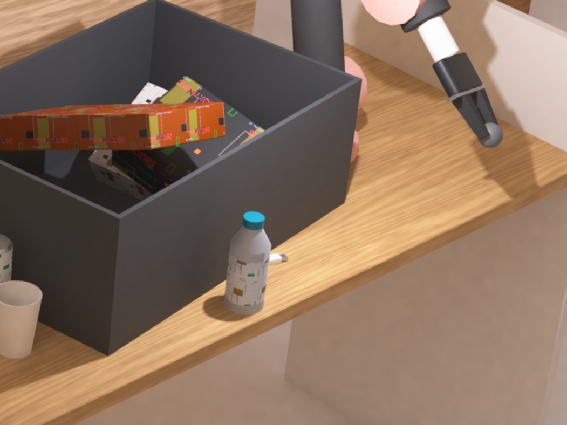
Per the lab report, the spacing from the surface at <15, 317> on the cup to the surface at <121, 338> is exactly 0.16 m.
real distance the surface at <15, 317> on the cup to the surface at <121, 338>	0.16 m
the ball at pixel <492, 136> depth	3.3 m
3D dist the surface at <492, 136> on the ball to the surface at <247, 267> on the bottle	0.5 m
